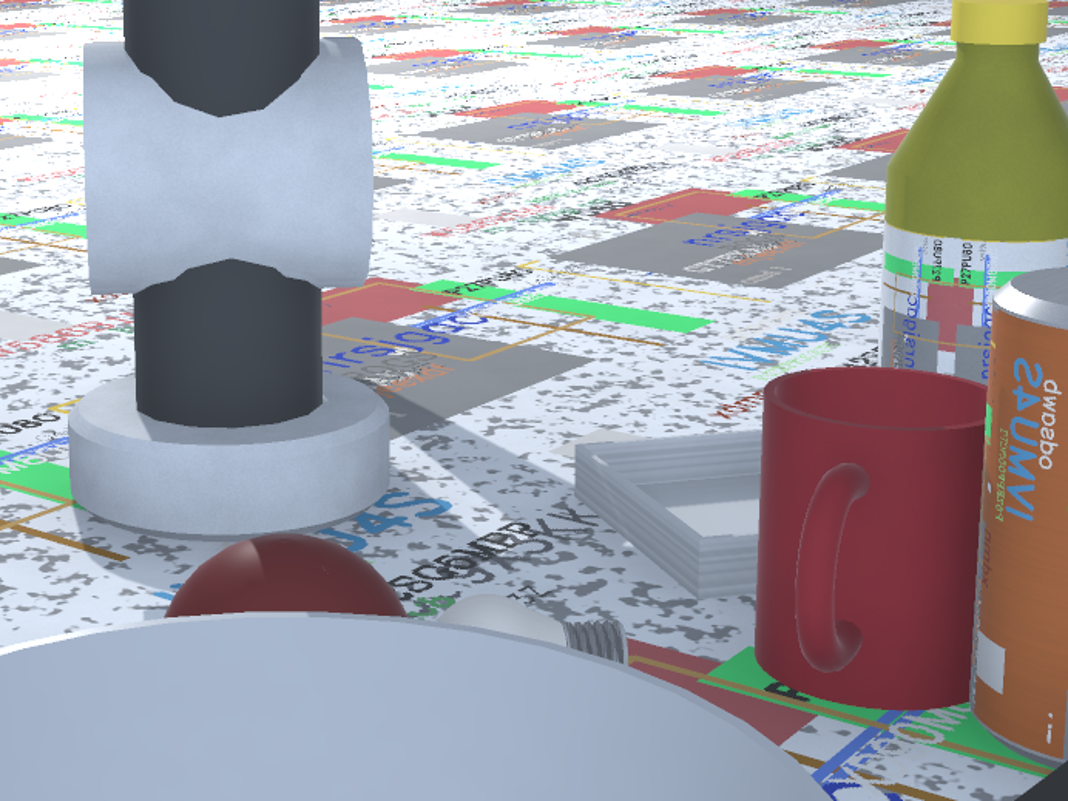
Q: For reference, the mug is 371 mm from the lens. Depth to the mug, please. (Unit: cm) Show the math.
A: Distance ~ 37.1 cm (as stated)
So the depth is 37.1 cm.
